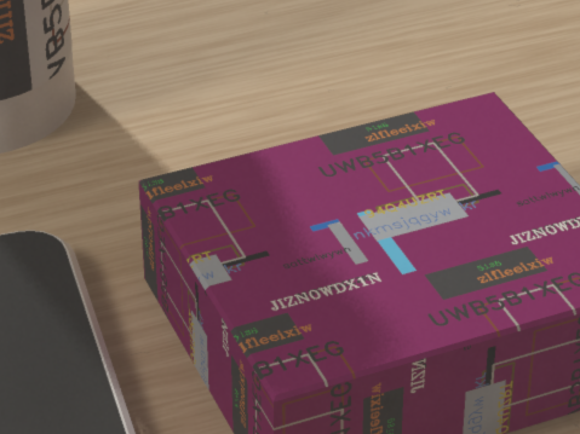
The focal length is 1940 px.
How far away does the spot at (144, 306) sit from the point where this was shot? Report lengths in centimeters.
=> The depth of the spot at (144, 306) is 42 cm.
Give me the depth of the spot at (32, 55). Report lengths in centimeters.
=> The spot at (32, 55) sits 45 cm from the camera.
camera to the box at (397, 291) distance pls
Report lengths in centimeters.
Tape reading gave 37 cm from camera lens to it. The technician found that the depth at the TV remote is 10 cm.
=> The box at (397, 291) is at a depth of 37 cm.
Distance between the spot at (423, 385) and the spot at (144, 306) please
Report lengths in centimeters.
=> Between the spot at (423, 385) and the spot at (144, 306), the distance is 7 cm.
